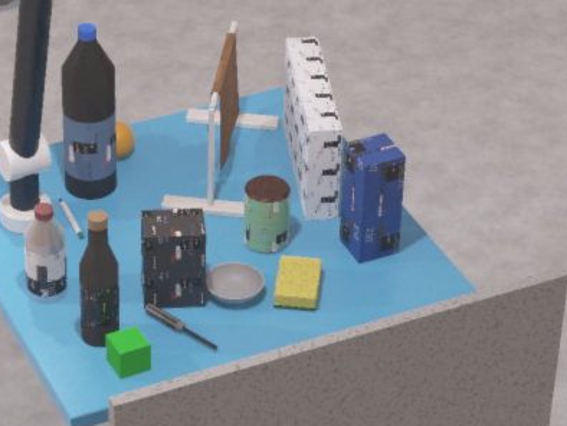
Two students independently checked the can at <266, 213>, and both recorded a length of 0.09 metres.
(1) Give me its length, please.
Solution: 0.09 metres
